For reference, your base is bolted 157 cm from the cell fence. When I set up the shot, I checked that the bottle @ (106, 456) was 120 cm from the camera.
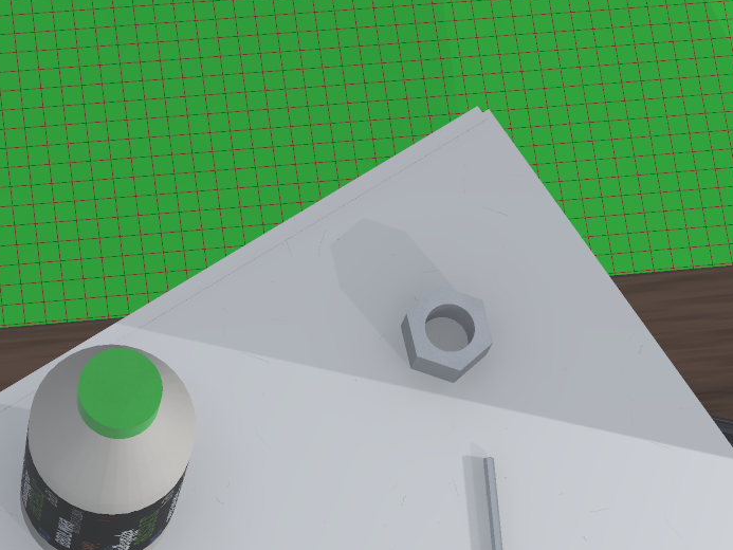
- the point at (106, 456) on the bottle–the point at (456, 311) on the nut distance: 22 cm
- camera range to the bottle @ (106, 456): 120 cm
